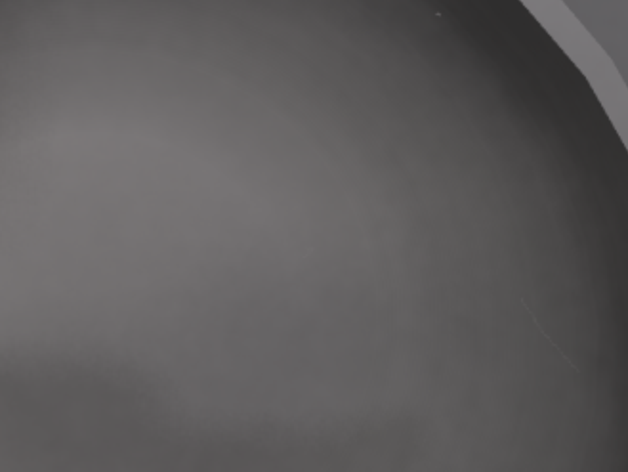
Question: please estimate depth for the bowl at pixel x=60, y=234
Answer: 0.143 m

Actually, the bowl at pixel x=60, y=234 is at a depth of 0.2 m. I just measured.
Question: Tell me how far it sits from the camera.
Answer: 0.2 m

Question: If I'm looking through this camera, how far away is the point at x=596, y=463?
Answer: 0.189 m

